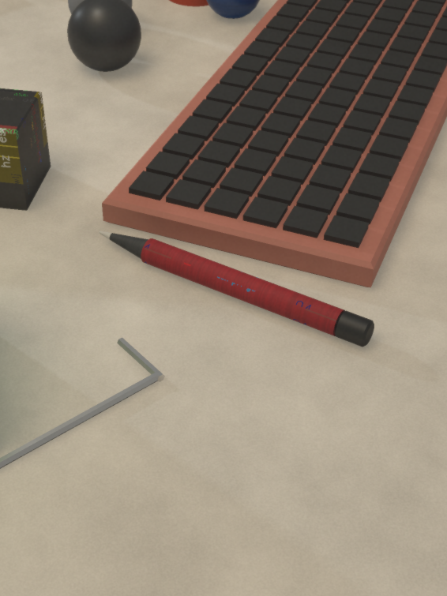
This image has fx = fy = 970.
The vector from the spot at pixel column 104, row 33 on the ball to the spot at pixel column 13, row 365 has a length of 9.4 inches.
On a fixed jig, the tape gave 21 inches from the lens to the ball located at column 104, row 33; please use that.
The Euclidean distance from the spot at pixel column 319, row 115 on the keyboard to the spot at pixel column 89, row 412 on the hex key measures 8.6 inches.
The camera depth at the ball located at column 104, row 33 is 21 inches.
